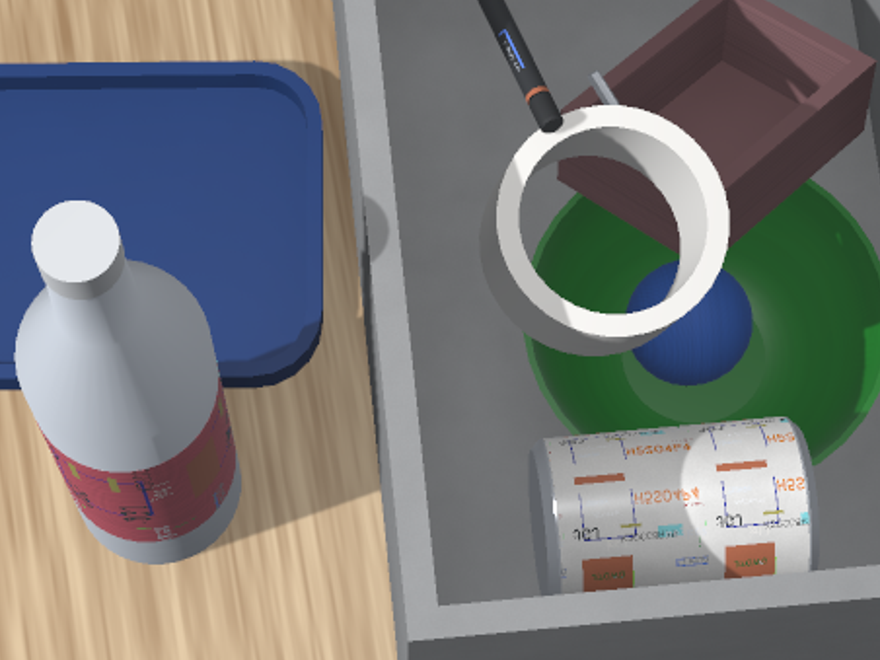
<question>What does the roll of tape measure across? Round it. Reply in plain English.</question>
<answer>Measured across, the roll of tape comes to 10 cm.</answer>
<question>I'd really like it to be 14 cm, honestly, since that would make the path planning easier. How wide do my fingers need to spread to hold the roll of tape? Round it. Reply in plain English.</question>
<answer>Measured across, the roll of tape comes to 10 cm.</answer>
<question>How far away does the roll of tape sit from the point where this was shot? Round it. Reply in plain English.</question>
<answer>The distance from the camera to the roll of tape is 100 cm.</answer>
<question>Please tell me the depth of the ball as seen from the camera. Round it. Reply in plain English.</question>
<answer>The ball has a depth from the camera of 107 cm.</answer>
